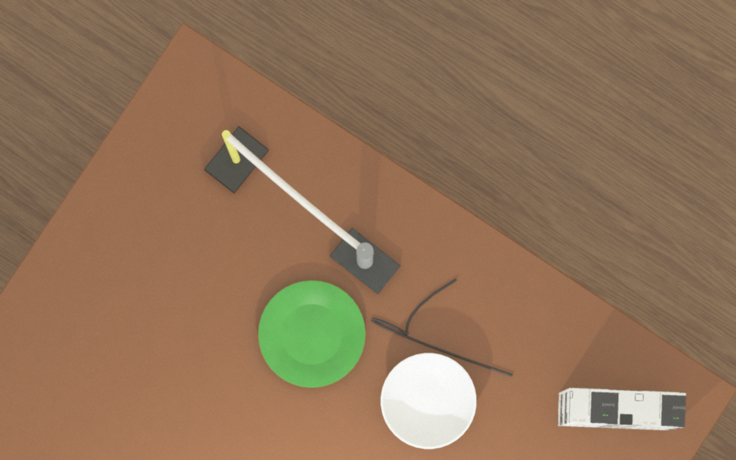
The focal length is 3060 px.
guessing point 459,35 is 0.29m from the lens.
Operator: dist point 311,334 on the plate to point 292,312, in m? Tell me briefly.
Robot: 0.05m
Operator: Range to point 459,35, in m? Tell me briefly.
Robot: Somewhere near 6.28m.
